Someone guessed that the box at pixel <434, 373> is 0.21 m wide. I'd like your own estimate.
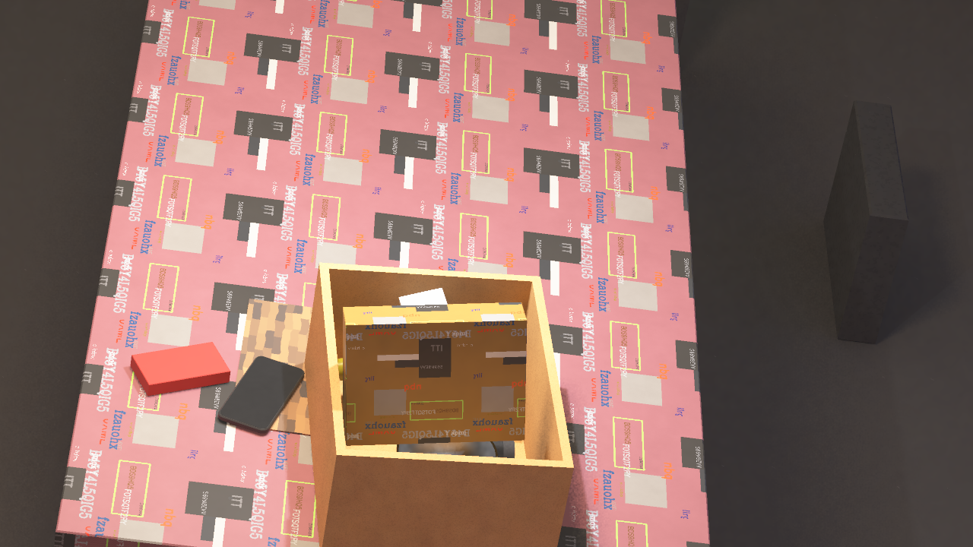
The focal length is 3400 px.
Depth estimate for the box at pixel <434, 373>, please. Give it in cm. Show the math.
True span ≈ 23.3 cm
Opposite edges: (343, 376), (525, 371)
Span in pixels = √((525 − 343)² + (376 − 371)²) = 182 px
Distance from the camera = focal length × true span / span in pixels = 3400 × 23.3 / 182 = 435.3 cm
